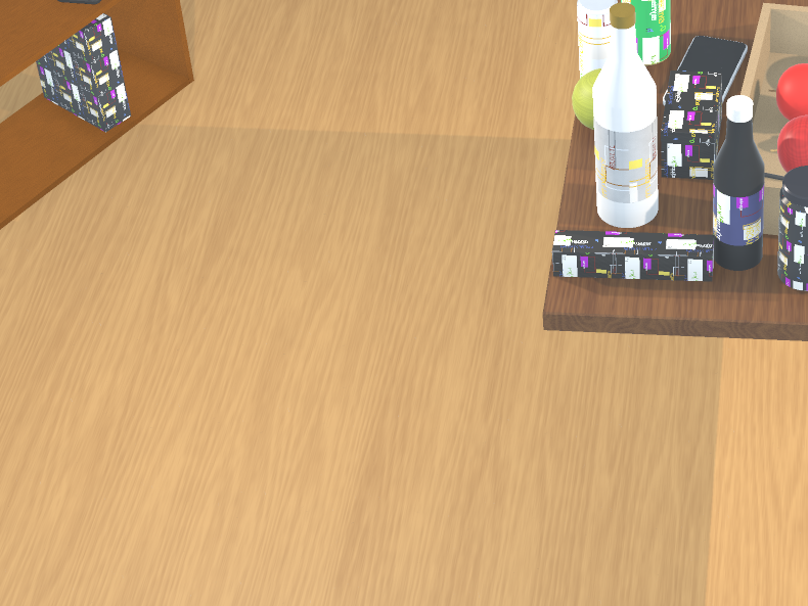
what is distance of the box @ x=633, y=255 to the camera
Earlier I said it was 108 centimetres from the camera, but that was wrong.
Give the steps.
True size ≈ 5.5 cm
Edges: (632, 278), (633, 232)
Apparent size = sqrt((633 - 632)^2 + (278 - 232)^2) = 46 px
Focal length ≈ 2220 px
Distance = focal length * true size / apparent size = 2220 * 5.5 / 46 = 265.4 cm
